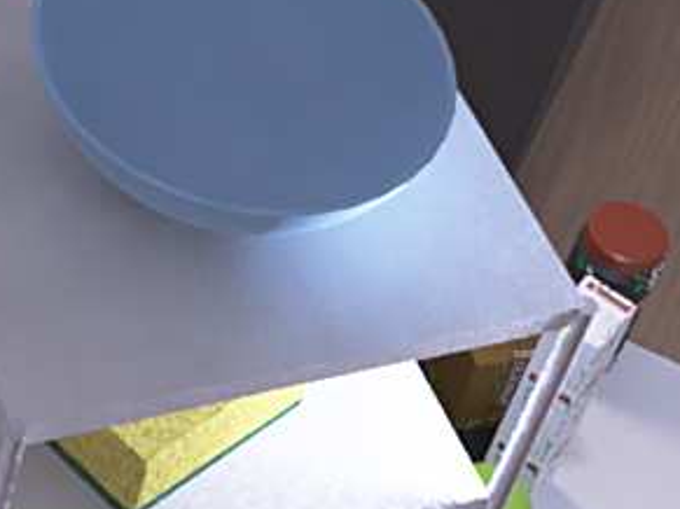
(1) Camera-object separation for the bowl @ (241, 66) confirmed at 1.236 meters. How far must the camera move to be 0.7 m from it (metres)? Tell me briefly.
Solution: It works out to 0.536 m.
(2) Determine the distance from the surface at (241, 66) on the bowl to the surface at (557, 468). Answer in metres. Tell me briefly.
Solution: 0.895 m
